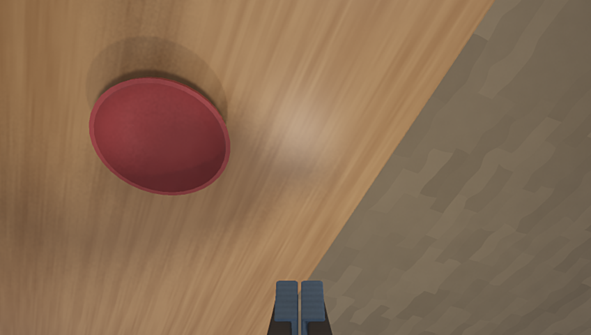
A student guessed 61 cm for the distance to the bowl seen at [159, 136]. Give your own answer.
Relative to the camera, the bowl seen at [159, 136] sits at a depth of 28.4 cm.
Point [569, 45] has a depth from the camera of 87.4 cm.
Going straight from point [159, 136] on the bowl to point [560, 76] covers 96.5 cm.
